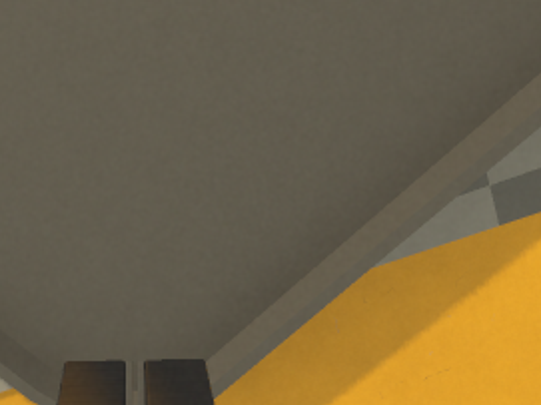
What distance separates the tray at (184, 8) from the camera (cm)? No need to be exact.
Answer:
Seen from the camera, the tray at (184, 8) lies at a depth of 19 cm.
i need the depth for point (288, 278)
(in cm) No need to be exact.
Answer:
The distance between the lens and point (288, 278) is 22 cm.
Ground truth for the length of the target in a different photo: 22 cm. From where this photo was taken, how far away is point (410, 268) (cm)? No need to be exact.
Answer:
The range from the camera to point (410, 268) is 23 cm.
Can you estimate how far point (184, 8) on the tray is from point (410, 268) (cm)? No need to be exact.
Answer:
The vector from point (184, 8) on the tray to point (410, 268) has a length of 11 cm.
